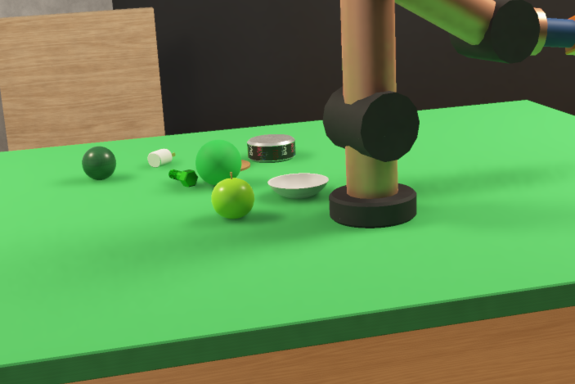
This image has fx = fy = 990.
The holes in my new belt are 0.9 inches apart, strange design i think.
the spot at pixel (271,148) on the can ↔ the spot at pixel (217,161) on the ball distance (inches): 7.3
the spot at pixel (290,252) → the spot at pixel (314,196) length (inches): 10.5
